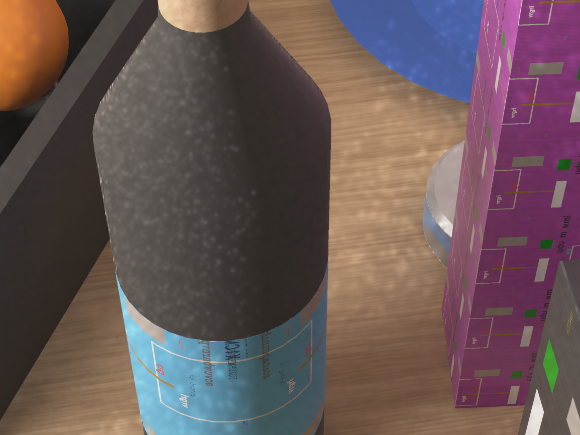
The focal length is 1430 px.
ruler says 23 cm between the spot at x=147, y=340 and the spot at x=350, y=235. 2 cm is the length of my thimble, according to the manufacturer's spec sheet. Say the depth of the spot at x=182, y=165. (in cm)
49 cm.

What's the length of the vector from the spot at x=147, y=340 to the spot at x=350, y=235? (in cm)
23 cm.

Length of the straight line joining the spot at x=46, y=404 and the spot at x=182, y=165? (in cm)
27 cm.

